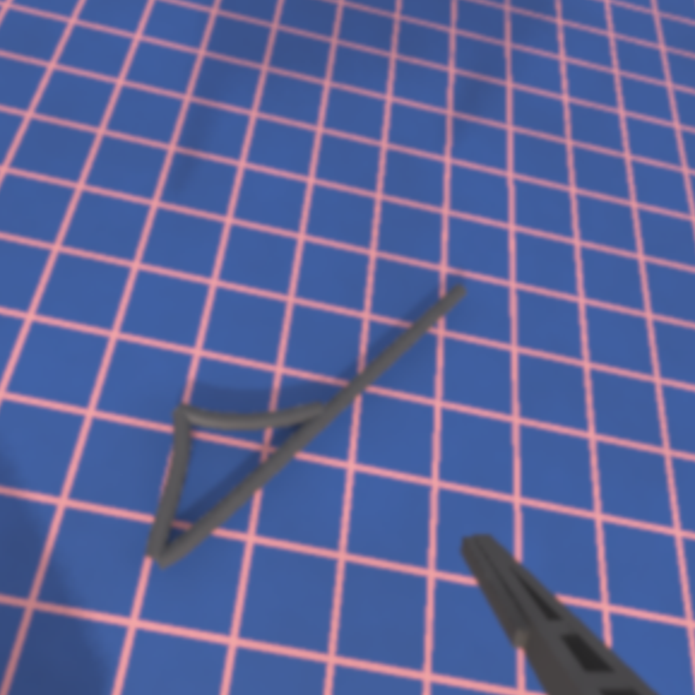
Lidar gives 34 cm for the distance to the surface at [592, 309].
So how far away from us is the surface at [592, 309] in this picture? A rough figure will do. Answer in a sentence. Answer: The depth is 34 cm.
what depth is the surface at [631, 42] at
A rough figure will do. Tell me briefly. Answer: 48 cm.
